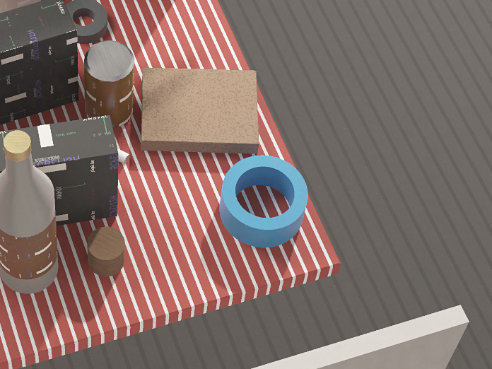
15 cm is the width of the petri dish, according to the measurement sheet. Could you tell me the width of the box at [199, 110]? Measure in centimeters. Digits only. 16
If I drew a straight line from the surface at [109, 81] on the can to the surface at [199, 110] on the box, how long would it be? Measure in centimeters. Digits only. 15
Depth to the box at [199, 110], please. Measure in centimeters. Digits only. 188
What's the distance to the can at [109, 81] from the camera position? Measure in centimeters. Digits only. 180
